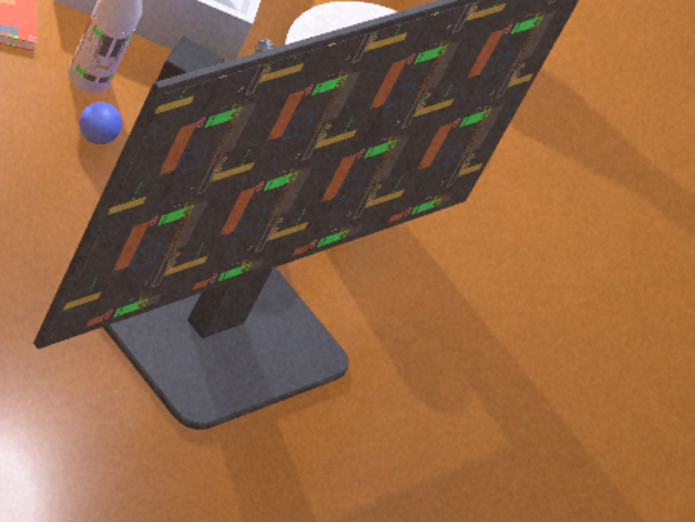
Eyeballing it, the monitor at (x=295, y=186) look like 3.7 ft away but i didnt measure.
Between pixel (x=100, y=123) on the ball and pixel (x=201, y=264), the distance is 1.1 ft.
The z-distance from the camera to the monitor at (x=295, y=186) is 10.7 ft.
